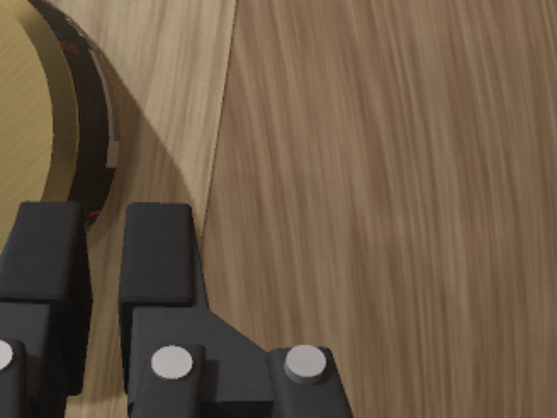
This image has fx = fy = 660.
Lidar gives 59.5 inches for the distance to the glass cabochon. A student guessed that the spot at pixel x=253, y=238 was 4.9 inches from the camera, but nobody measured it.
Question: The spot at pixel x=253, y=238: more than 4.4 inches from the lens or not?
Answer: Yes

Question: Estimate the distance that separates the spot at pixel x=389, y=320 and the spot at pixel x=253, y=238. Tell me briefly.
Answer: Close to 1.6 inches.

